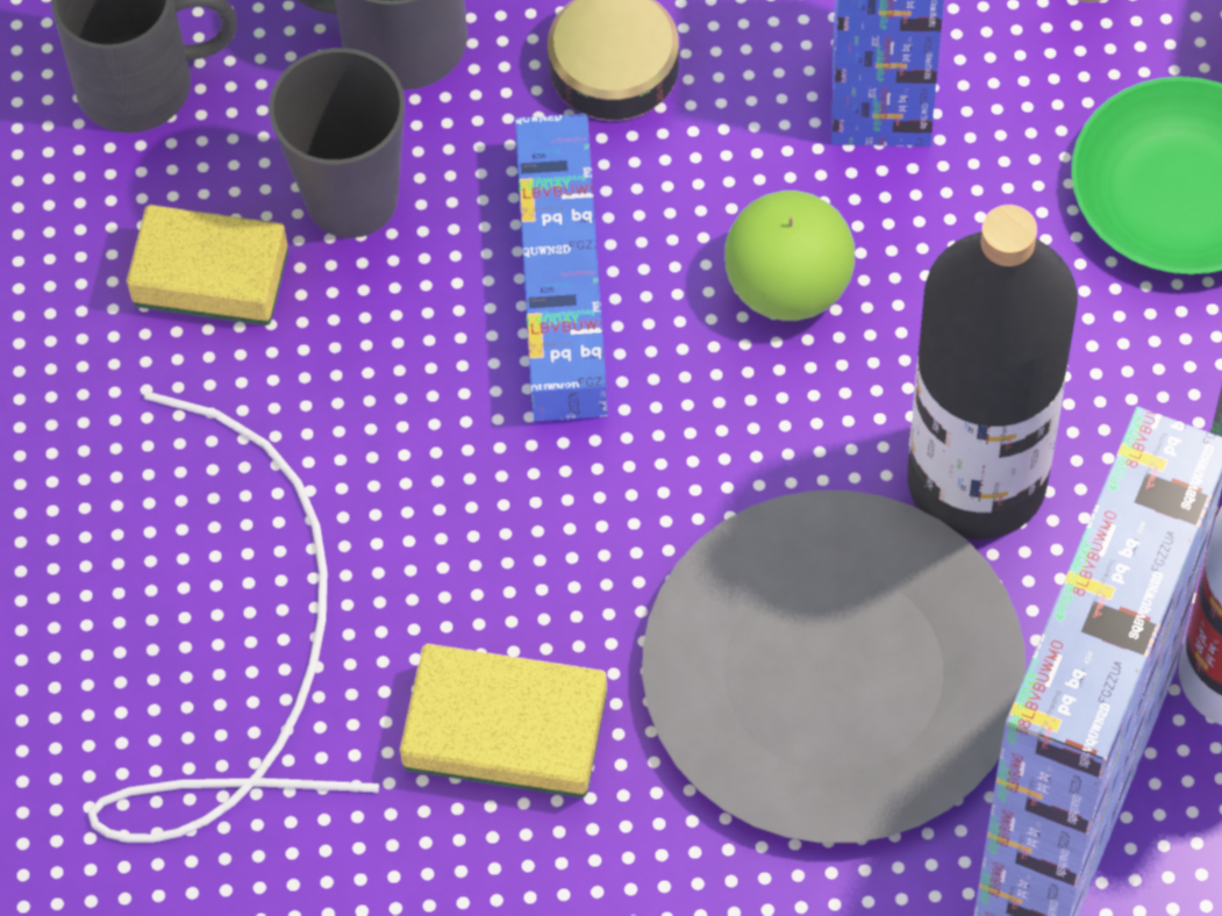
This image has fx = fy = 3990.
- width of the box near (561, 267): 5 centimetres
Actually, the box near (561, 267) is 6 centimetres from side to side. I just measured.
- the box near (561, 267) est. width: 6 centimetres
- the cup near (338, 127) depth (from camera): 339 centimetres
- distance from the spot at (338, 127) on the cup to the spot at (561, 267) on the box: 24 centimetres
